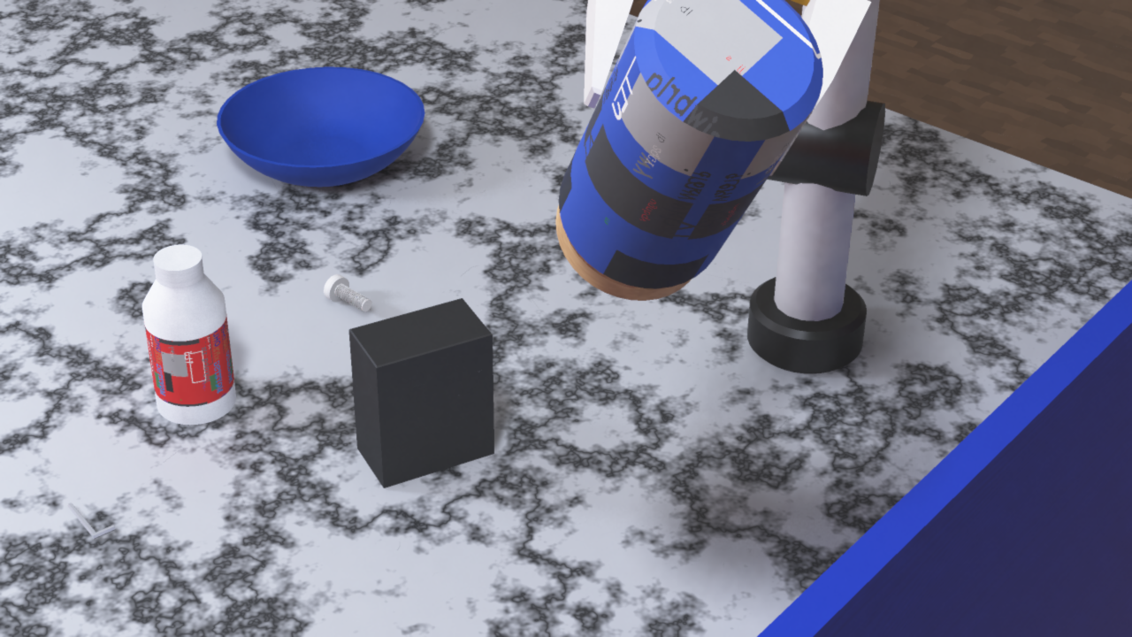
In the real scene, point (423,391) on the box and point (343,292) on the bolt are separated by 20.5 cm, point to point.
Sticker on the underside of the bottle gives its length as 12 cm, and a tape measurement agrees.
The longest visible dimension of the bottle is 12 cm.
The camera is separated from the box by 112.4 cm.
